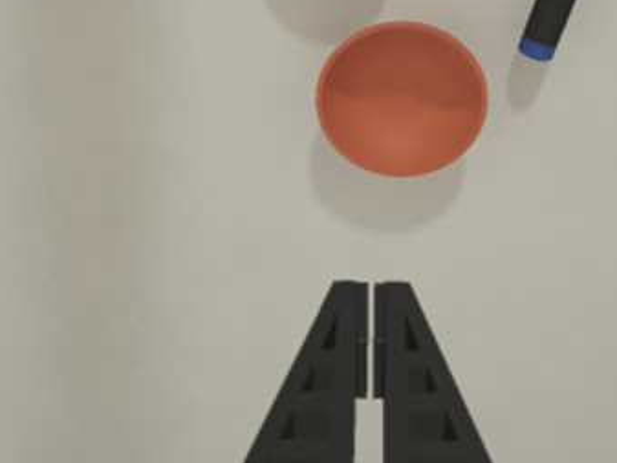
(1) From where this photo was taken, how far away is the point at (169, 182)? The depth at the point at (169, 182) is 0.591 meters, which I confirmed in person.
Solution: 0.591 meters
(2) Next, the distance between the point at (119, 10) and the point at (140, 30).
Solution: Roughly 0.017 meters
